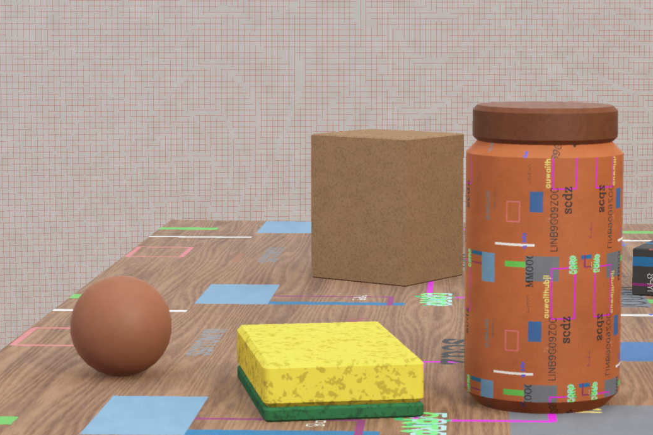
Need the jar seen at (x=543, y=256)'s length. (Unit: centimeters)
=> 12.9
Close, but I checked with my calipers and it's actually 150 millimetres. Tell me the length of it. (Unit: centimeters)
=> 15
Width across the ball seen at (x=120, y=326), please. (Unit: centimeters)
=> 5.2
